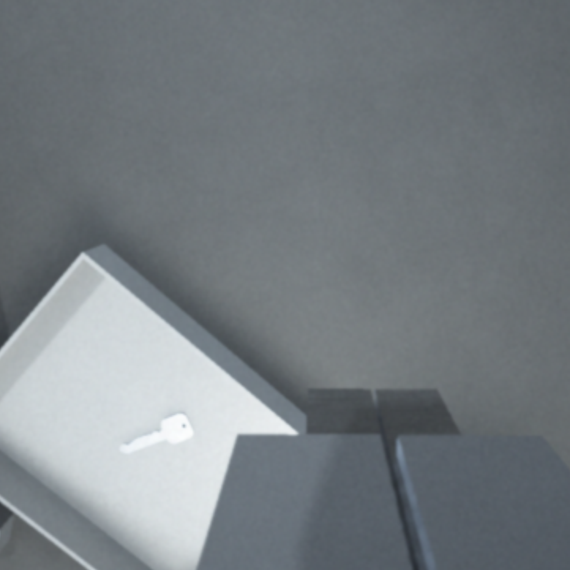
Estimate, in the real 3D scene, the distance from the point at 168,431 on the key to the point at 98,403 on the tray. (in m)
0.051 m.

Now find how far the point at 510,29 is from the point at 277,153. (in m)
0.162 m.

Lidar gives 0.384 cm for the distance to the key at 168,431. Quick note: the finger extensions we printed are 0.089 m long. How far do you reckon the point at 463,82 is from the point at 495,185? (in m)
0.067 m.

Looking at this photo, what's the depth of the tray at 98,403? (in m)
0.386 m.

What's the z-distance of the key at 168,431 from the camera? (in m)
About 0.384 m, going by the photo. Is 0.384 cm a typo?

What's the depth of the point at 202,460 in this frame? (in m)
0.391 m.

